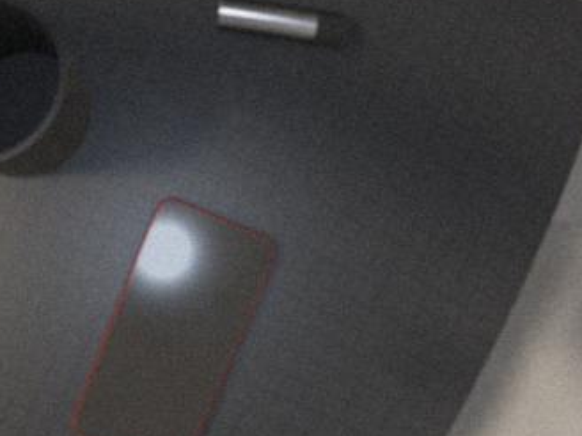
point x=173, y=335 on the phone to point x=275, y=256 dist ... 71 mm
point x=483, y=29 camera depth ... 373 mm
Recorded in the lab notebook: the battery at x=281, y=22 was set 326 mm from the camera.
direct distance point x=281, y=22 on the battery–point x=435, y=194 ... 134 mm
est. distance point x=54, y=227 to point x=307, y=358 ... 161 mm
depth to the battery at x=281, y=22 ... 326 mm
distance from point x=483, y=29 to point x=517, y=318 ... 645 mm
